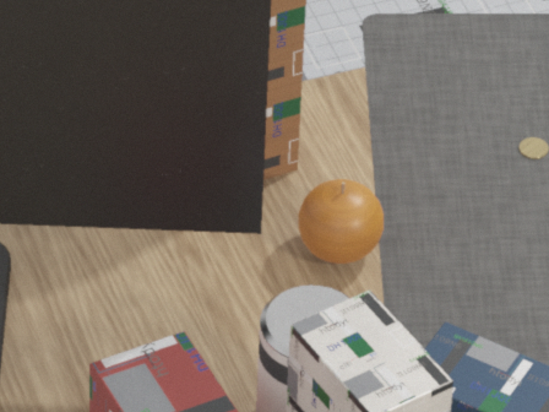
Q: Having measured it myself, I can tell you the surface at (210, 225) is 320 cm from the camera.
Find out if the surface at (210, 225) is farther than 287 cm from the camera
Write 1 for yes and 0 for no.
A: 1
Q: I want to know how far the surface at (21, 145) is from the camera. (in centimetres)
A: roughly 314 cm
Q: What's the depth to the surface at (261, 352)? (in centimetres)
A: roughly 314 cm
